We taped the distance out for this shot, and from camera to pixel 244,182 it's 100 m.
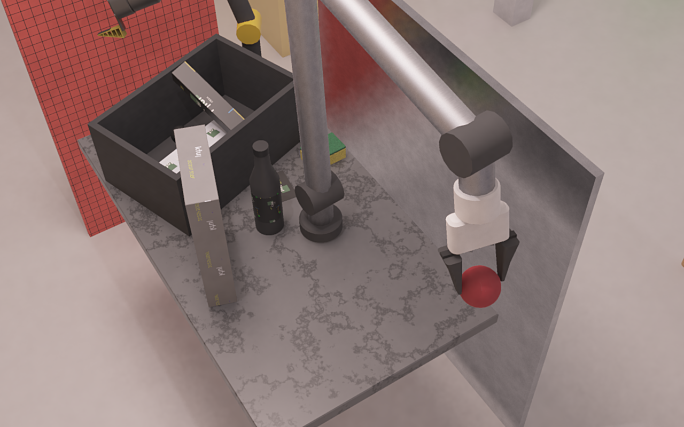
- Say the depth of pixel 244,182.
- About 1.8 m, going by the photo. Is 100 m a typo?
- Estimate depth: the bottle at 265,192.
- Around 1.7 m
